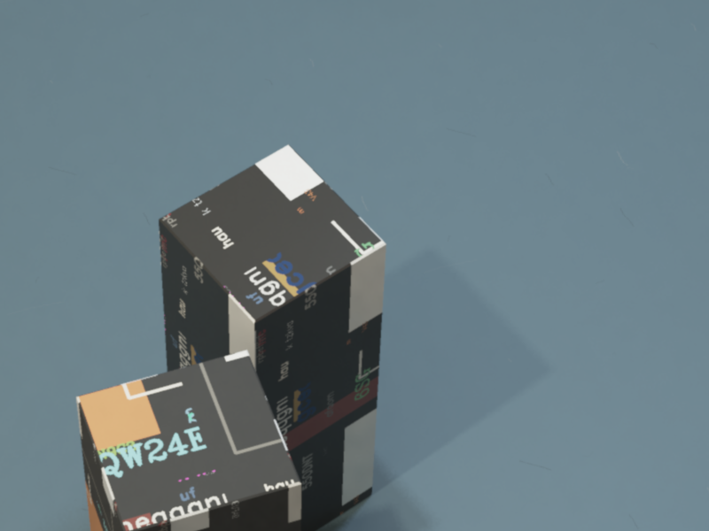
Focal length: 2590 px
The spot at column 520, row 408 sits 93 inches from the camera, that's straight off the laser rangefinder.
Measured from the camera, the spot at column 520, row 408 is 93 inches away.
